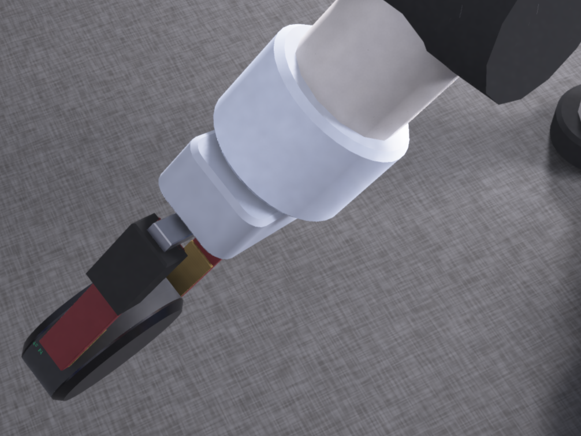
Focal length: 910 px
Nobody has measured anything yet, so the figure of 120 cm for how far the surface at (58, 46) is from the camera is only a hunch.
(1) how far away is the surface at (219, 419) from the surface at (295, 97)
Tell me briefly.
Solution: The straight-line distance between the surface at (295, 97) and the surface at (219, 419) is 41.8 cm.
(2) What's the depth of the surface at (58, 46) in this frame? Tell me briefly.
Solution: Along the camera's viewing axis, the surface at (58, 46) is 95.7 cm out.
